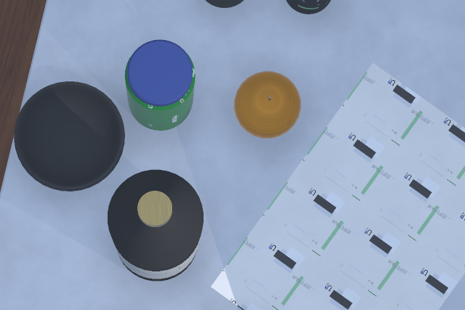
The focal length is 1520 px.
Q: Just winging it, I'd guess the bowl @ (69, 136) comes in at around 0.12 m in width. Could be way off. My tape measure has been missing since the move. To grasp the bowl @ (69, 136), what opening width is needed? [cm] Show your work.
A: Distance from the camera ≈ 159.7 cm
Opposite edges: (14, 136), (124, 136)
Apparent size = 124 - 14 = 110 px
True size = distance from the camera * apparent size / focal length = 159.7 * 110 / 1520 = 11.6 cm
